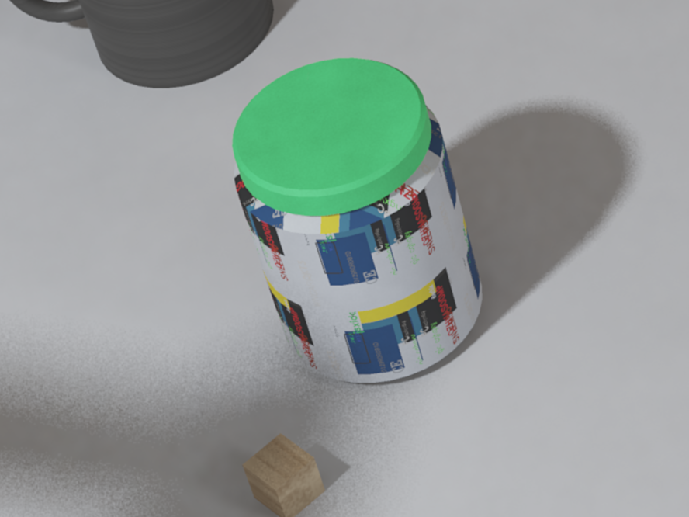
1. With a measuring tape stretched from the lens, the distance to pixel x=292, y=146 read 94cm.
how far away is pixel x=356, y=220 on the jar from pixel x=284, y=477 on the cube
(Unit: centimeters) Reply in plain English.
The distance from pixel x=284, y=477 on the cube to pixel x=356, y=220 on the jar is 8.7 cm.
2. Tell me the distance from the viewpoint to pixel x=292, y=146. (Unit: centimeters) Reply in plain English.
The z-distance from the camera to pixel x=292, y=146 is 94 cm.
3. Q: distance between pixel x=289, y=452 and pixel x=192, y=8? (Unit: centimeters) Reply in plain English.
Measured in 3D, the distance from pixel x=289, y=452 to pixel x=192, y=8 is 21.1 cm.
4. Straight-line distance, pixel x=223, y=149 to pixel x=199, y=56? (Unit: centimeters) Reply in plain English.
The direct distance between pixel x=223, y=149 and pixel x=199, y=56 works out to 4.2 cm.
